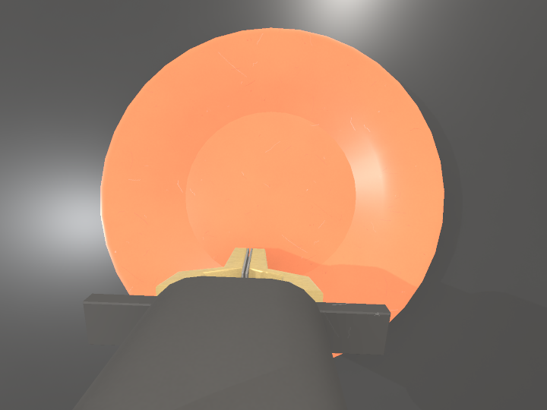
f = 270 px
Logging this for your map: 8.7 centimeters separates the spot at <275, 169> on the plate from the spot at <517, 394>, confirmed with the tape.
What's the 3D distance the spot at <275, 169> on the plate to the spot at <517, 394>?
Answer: 8.7 centimeters
